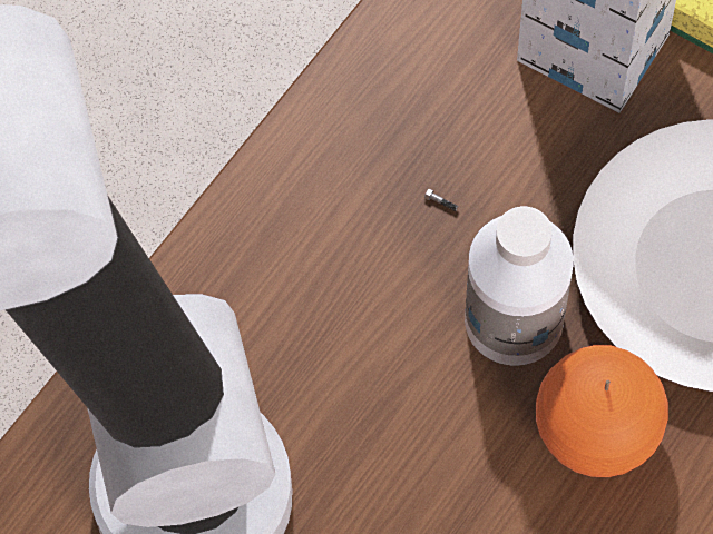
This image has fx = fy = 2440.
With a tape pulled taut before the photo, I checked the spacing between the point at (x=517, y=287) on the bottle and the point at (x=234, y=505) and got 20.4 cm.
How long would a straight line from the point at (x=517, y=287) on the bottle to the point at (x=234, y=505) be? 20.4 cm
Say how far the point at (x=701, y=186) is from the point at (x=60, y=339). Roughly 53.2 cm
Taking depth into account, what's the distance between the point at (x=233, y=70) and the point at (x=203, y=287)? Roughly 88.1 cm
